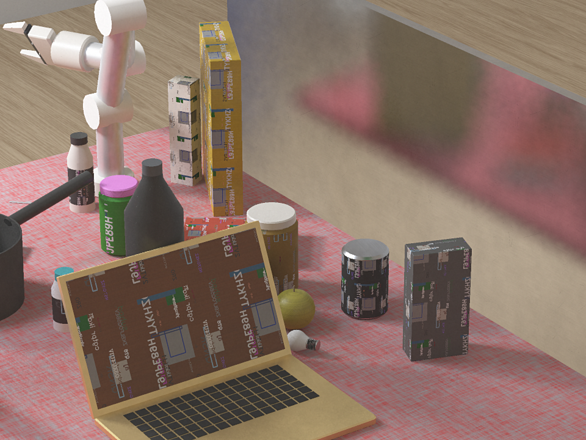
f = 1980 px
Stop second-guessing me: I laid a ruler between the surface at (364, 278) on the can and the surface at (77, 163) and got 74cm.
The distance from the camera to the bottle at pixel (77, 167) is 402cm.
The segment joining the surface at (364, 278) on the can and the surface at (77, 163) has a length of 74cm.
